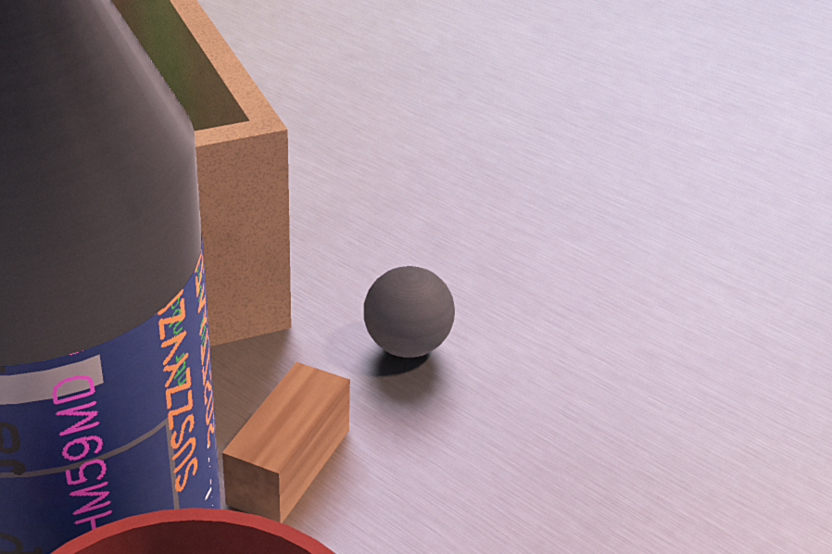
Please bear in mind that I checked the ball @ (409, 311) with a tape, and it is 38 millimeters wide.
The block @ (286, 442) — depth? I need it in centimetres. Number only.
48.1
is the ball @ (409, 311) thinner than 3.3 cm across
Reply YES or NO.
NO
